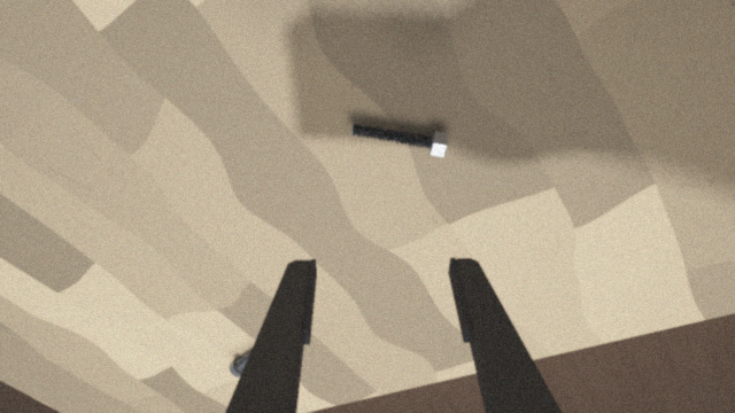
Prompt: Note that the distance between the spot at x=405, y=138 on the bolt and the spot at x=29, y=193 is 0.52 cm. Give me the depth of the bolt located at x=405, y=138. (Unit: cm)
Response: Roughly 18.5 cm from the viewpoint.

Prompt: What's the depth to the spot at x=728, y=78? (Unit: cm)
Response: Maybe 16.3 cm.

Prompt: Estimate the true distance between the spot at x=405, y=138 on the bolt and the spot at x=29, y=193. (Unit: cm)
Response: 0.52 cm can't be right. It looks like about 19.2 cm.

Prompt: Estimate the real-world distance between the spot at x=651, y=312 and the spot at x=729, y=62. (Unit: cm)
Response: Roughly 13.7 cm.

